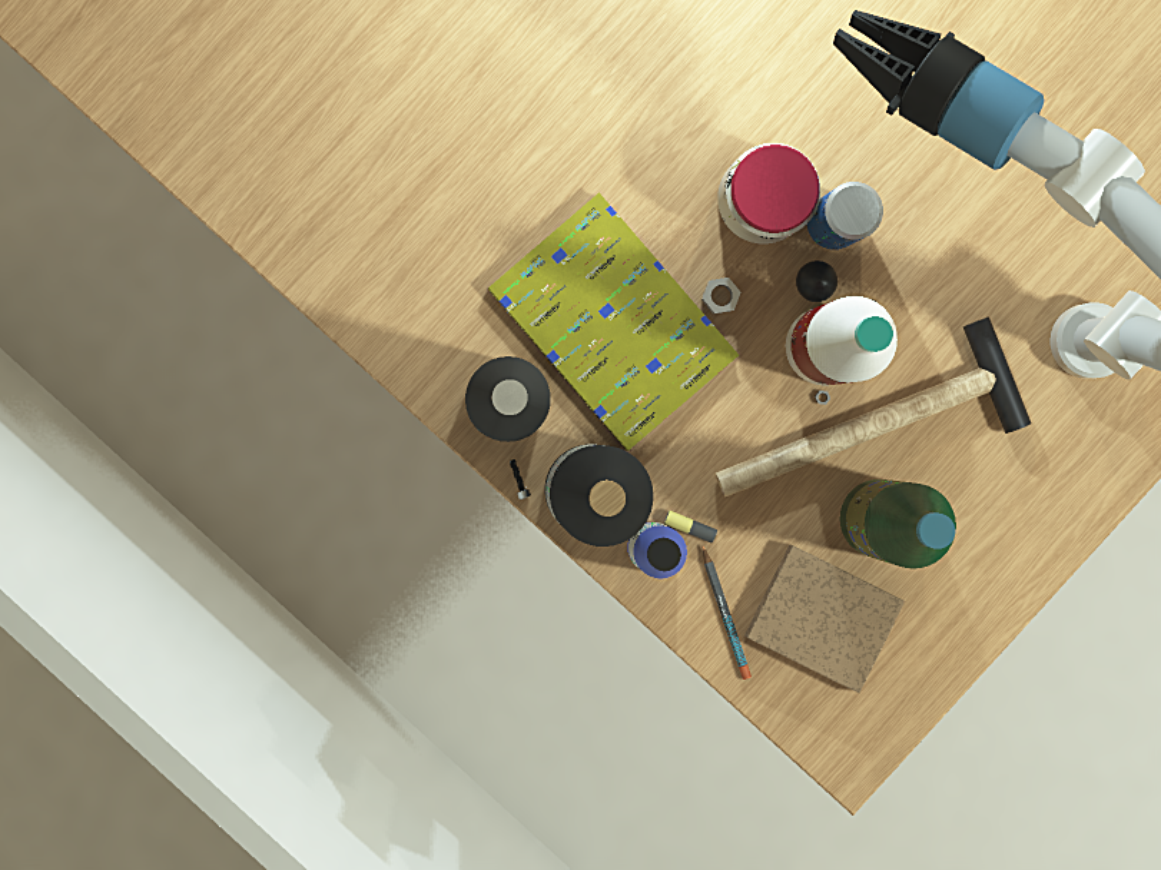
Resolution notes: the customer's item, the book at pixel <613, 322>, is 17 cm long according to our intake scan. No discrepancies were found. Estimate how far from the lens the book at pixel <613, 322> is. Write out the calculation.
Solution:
True size ≈ 17.0 cm (as stated)
Edges: (543, 240), (683, 403)
Size in pixels = √((683 - 543)² + (403 - 240)²) = 215 px
Focal length ≈ 2490 px
Distance = focal length · true size / size in pixels = 2490 · 17.0 / 215 = 196.9 cm
